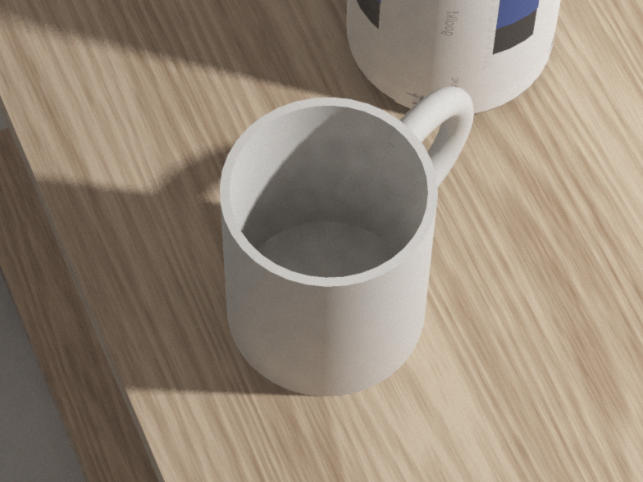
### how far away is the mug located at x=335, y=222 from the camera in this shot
31 inches

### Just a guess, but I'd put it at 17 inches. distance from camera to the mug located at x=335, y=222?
31 inches

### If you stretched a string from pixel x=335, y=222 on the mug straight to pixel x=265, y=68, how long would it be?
3 inches

